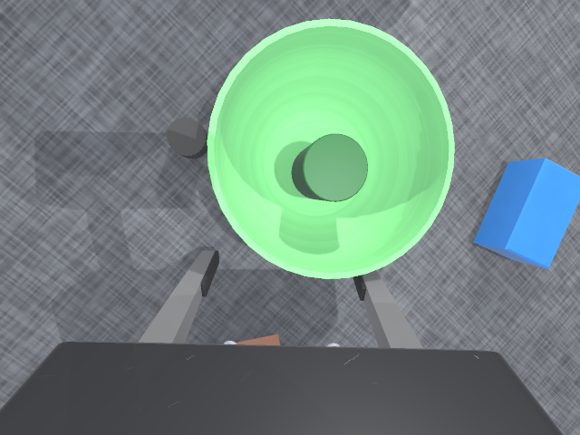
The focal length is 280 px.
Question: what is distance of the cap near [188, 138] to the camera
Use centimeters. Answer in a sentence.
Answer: Seen from the camera, the cap near [188, 138] lies at a depth of 15.4 centimetres.

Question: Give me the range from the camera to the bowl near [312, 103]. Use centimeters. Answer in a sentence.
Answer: The distance from the camera to the bowl near [312, 103] is 16.9 centimetres.

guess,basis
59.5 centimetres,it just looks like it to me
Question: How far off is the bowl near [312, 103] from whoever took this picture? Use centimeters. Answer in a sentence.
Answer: The bowl near [312, 103] is at a depth of 16.9 centimetres.

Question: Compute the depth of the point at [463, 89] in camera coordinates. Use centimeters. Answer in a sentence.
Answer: The camera is separated from the point at [463, 89] by 19 centimetres.

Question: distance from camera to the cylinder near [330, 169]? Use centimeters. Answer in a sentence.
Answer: The cylinder near [330, 169] is at a depth of 13.9 centimetres.

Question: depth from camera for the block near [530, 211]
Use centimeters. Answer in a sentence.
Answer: The depth of the block near [530, 211] is 17.5 centimetres.

